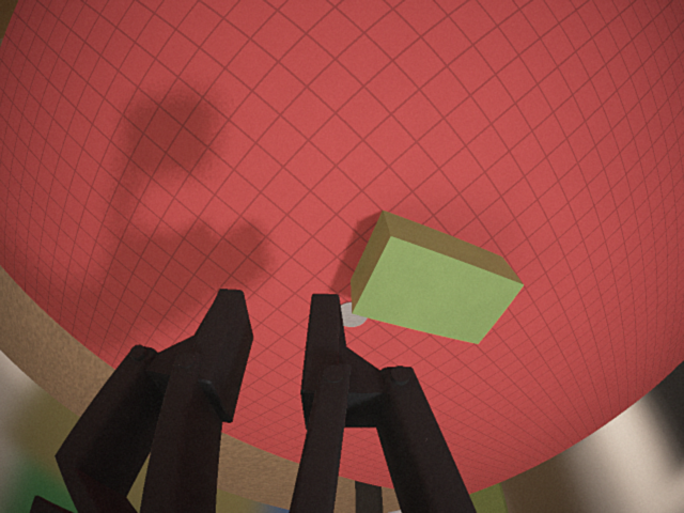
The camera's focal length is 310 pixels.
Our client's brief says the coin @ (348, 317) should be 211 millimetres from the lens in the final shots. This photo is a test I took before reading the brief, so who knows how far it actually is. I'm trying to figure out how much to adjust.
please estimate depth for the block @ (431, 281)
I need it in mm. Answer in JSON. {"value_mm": 168}
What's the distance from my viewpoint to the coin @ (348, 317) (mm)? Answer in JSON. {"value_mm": 226}
